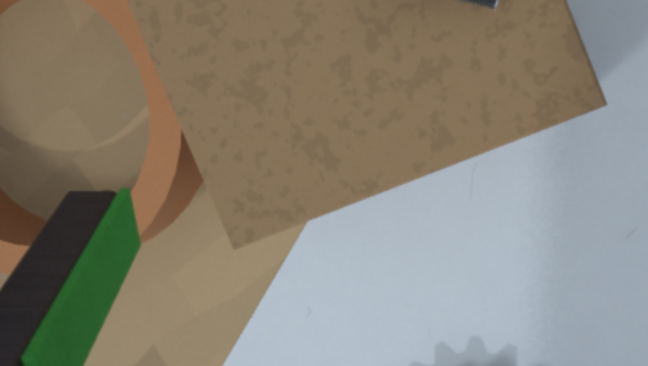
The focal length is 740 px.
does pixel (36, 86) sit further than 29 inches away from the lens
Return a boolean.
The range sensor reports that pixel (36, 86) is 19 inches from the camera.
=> False
